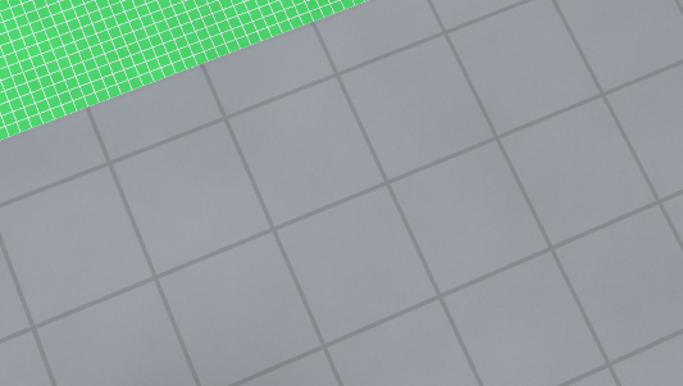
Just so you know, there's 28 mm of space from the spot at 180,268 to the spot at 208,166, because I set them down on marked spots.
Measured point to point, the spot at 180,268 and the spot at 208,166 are 28 mm apart.
